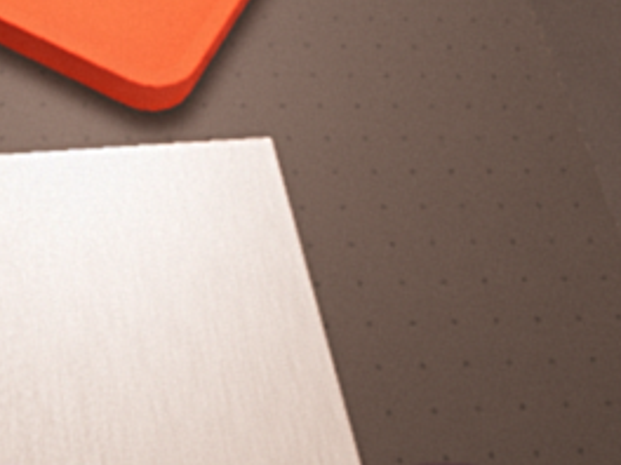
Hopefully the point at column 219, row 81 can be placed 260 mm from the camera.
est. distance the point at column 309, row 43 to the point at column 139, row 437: 206 mm
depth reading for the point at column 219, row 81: 402 mm
